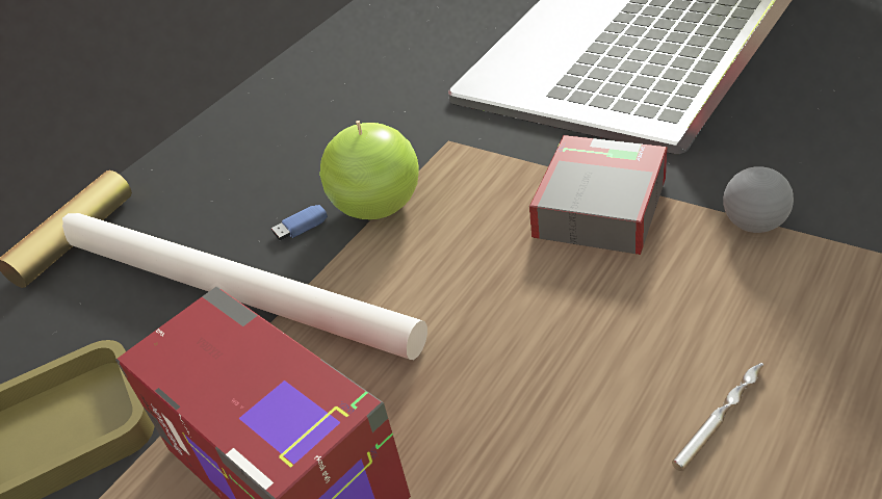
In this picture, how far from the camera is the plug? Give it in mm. 630 mm
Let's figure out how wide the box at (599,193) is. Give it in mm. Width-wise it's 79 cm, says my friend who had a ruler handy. 79 cm can't be right. It looks like about 79 mm.
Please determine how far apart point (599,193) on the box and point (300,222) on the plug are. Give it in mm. 217 mm
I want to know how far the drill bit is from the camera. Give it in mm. 457 mm
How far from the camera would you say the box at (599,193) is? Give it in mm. 573 mm
